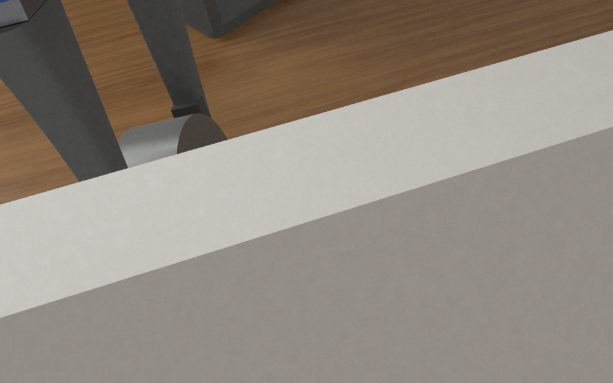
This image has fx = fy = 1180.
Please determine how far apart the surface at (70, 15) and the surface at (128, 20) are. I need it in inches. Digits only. 1.5
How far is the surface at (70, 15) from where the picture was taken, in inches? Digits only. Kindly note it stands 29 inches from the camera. 29
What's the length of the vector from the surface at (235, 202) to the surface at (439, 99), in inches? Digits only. 1.5
